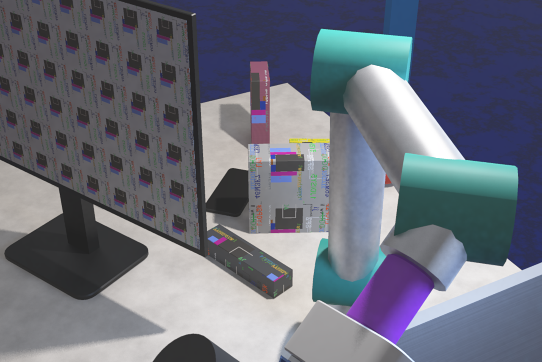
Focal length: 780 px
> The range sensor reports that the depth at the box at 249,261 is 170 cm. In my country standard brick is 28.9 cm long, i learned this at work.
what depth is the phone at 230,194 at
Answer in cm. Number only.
198.7
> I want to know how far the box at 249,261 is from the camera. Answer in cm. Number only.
170
